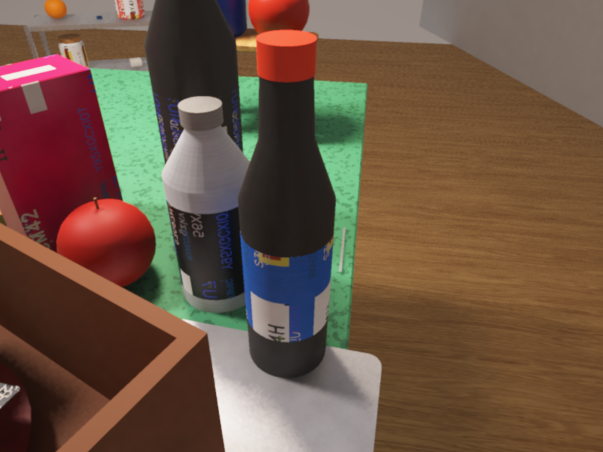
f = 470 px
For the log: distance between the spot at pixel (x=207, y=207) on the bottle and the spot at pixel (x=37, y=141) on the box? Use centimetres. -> around 18 centimetres
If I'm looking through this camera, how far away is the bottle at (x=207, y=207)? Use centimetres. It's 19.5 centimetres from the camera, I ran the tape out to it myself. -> 19.5 centimetres
